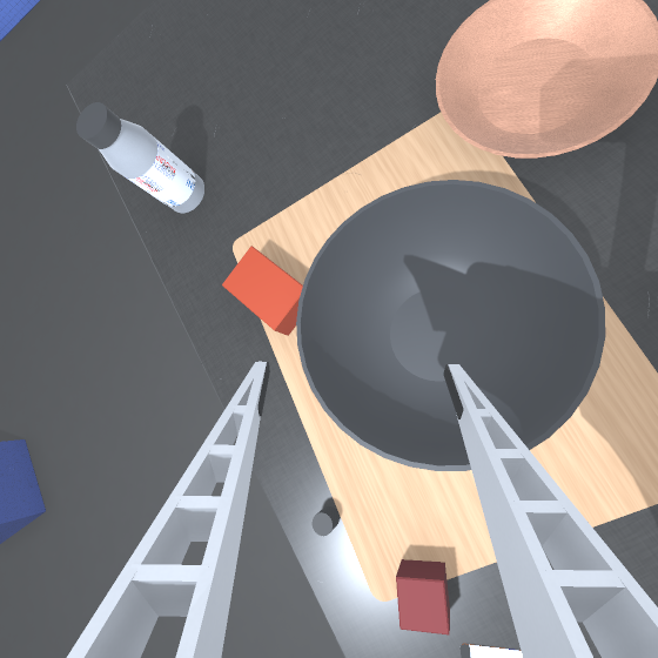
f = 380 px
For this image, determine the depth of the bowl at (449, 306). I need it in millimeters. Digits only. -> 289
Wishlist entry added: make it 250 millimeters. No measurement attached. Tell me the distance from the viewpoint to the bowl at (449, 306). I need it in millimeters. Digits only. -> 289
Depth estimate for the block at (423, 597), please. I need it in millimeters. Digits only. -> 238
